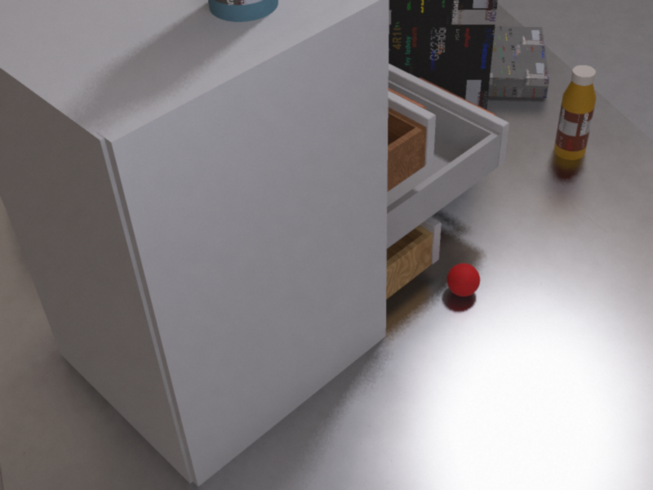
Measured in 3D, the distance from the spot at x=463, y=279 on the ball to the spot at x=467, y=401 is 15.5 cm.
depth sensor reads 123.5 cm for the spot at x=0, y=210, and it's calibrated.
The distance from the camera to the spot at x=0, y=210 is 123.5 cm.
